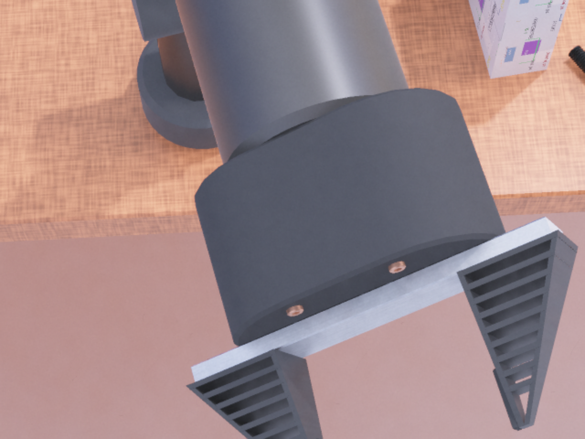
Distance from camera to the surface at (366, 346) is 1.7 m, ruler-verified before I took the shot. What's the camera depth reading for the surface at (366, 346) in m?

The camera is 1.7 m from the surface at (366, 346).

